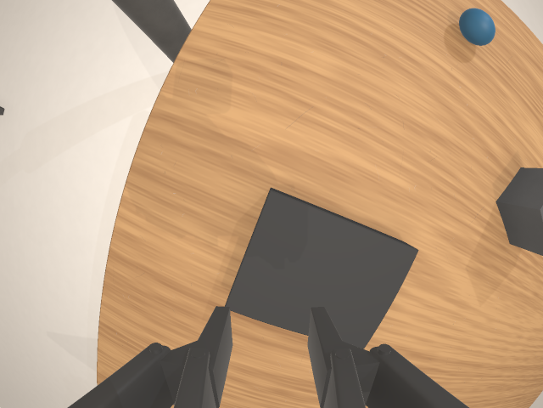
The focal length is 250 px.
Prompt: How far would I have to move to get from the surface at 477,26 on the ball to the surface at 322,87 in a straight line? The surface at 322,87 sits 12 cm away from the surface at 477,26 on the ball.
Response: 12 cm.

